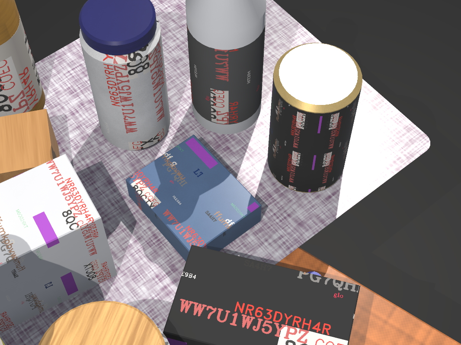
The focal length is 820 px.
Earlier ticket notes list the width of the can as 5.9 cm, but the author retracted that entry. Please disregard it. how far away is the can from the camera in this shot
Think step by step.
Physical span ≈ 6.4 cm
Edges: (271, 108), (352, 126)
Span in the image = √((352 − 271)² + (126 − 108)²) = 83 px
Distance = focal length × physical span / span in the image = 820 × 6.4 / 83 = 63.2 cm
